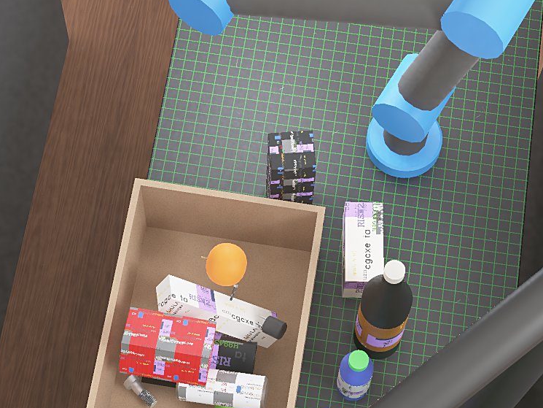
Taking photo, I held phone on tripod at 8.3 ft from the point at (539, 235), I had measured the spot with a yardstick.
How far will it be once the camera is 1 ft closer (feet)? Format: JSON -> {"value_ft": 7.3}
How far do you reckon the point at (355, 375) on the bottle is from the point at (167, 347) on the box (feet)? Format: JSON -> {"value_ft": 0.9}
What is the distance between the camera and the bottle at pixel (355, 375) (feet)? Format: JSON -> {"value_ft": 6.7}
